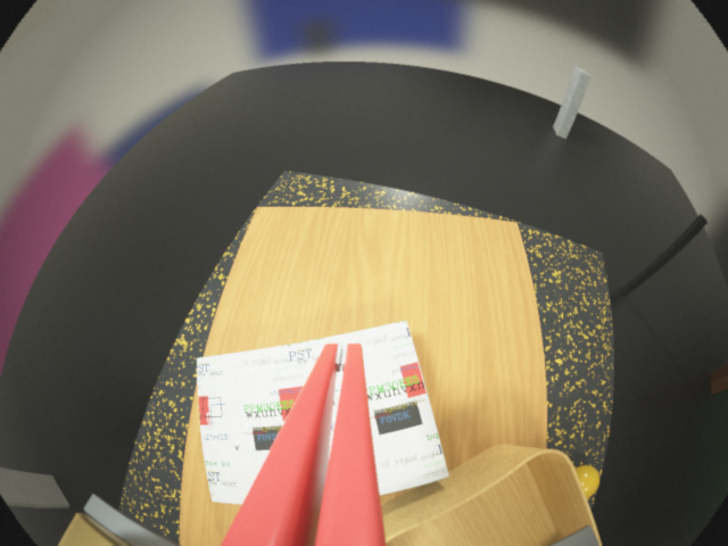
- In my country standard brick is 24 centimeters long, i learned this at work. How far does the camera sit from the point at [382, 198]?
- approximately 36.6 centimeters
